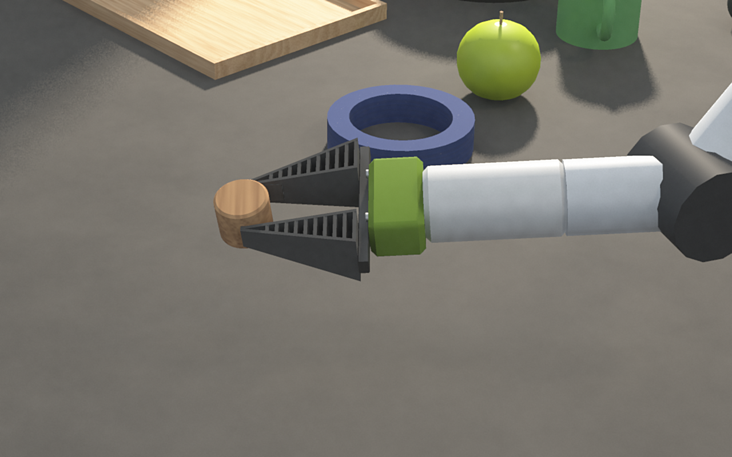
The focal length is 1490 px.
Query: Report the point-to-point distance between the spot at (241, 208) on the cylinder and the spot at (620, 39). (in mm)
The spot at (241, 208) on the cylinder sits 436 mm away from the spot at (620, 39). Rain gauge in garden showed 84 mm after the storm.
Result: 436
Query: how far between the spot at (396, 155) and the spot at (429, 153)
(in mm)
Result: 19
